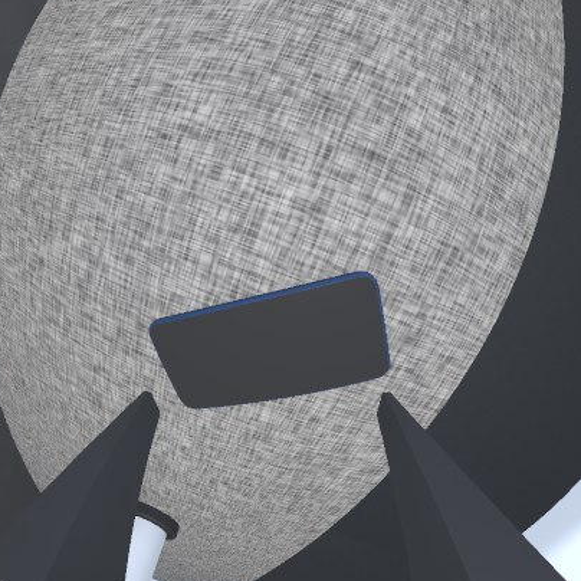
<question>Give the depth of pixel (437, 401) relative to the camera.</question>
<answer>19.3 cm</answer>
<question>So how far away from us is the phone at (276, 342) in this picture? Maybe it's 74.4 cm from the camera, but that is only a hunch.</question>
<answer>17.4 cm</answer>
